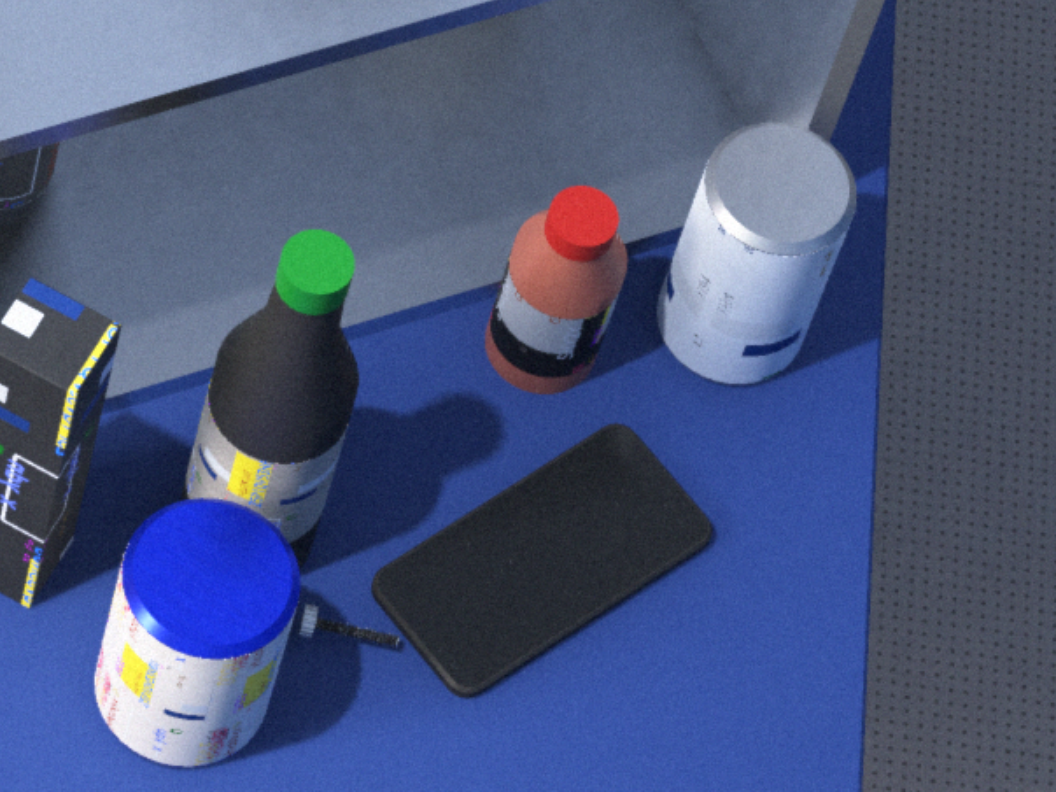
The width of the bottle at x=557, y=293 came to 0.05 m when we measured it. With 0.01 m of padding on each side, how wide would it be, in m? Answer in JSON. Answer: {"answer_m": 0.07}
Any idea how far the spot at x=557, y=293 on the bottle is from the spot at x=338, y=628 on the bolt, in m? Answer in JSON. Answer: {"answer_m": 0.17}
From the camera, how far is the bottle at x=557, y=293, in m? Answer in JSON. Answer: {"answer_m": 2.93}
